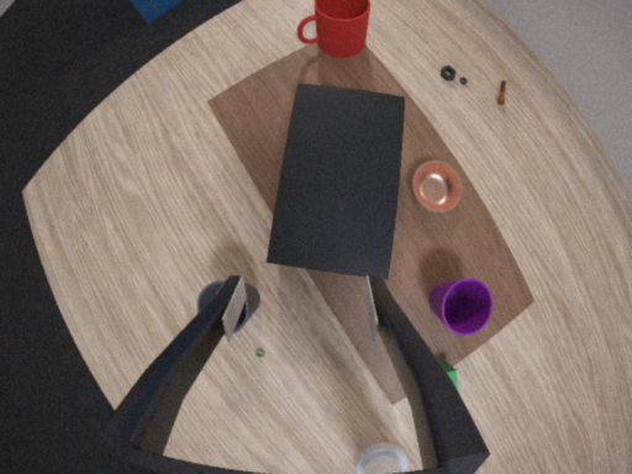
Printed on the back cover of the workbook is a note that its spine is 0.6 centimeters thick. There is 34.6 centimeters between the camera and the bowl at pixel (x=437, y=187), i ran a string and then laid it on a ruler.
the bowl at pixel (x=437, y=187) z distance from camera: 34.6 centimeters
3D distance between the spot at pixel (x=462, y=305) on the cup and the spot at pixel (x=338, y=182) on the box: 20 centimeters
